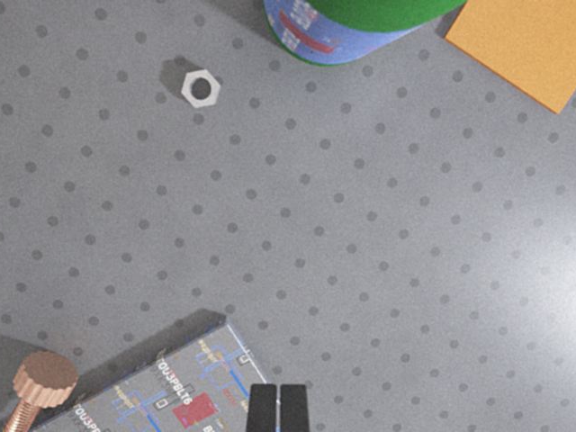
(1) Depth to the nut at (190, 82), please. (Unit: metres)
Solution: About 0.22 m.
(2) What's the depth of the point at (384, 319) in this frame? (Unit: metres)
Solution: About 0.263 m.
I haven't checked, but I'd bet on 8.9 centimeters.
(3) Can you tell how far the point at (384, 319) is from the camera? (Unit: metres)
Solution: About 0.263 m.
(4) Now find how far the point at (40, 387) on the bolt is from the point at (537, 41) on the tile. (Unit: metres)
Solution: About 0.3 m.
